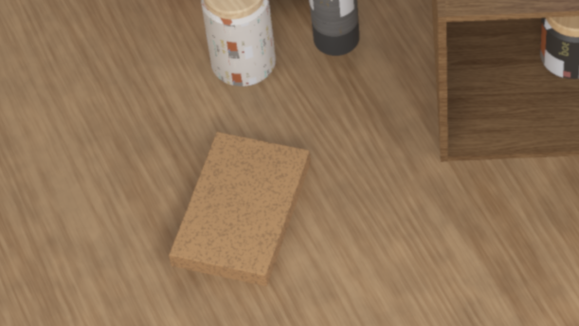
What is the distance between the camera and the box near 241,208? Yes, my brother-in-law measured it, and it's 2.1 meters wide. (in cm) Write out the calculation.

2.1 meters can't be right, so I'll go by the picture.
Real size ≈ 12.5 cm
Edge pixels: (194, 191), (288, 225)
Size in pixels = √((288 - 194)² + (225 - 191)²) = 100 px
Focal length ≈ 2070 px
Distance = focal length · real size / size in pixels = 2070 · 12.5 / 100 = 258.8 cm
